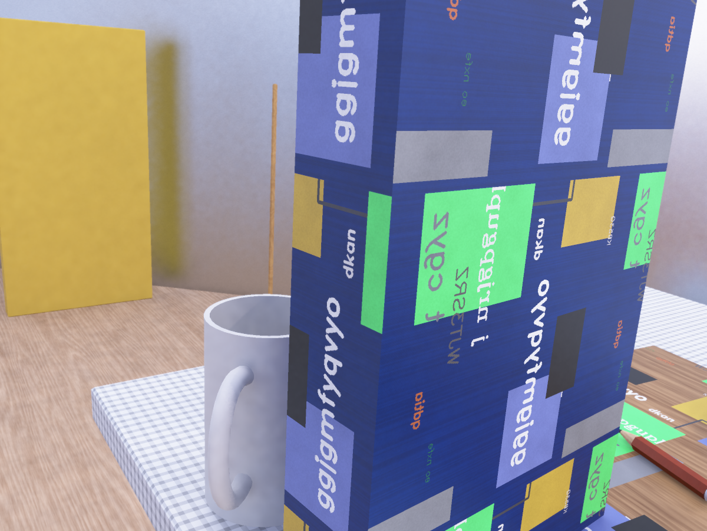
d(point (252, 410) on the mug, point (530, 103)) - 19.9 cm.
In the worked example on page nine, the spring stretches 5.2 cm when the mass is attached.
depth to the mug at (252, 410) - 33.8 cm.
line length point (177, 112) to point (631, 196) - 270.1 cm.
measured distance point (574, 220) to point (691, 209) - 256.1 cm.
